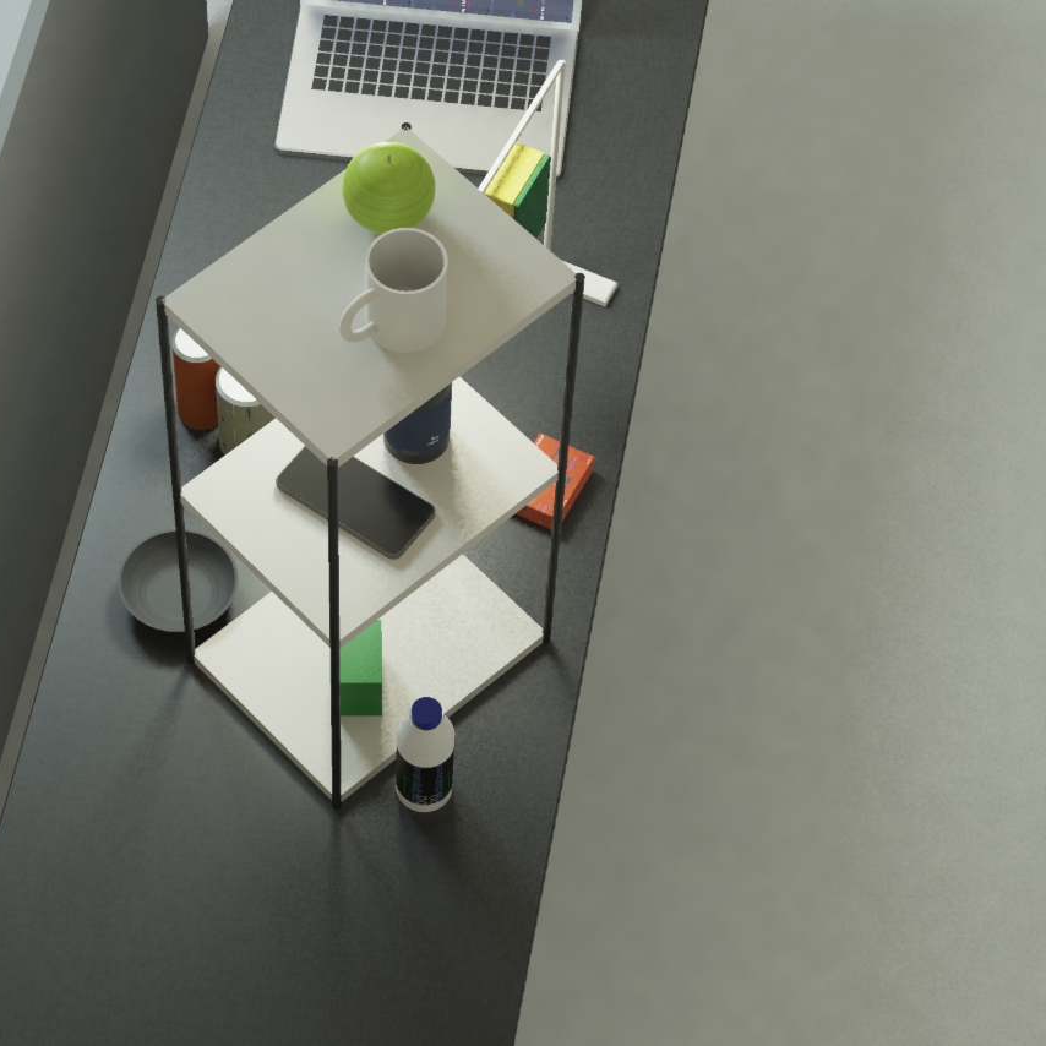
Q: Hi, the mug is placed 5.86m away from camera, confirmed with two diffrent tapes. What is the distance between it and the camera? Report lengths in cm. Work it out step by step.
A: Distance from the camera ≈ 586.0 cm, as given
No estimate is needed, so the answer is 586.0 cm.
